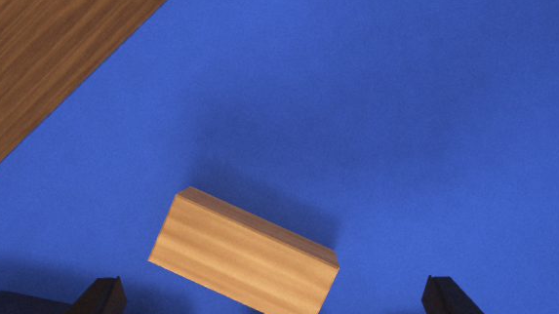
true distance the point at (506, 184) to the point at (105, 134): 22.1 cm
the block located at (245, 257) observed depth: 18.1 cm
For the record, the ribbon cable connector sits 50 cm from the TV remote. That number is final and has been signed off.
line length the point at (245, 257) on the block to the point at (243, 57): 10.5 cm
